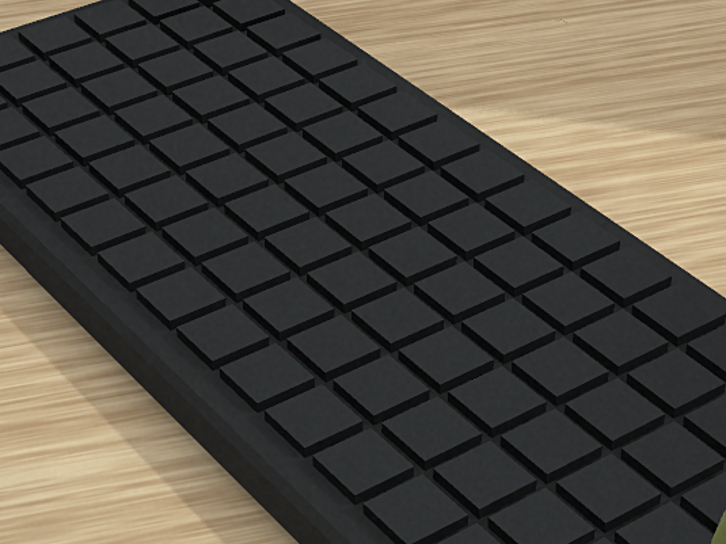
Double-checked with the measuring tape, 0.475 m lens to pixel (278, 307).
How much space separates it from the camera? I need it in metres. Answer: 0.475
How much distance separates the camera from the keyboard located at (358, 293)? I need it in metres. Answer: 0.48
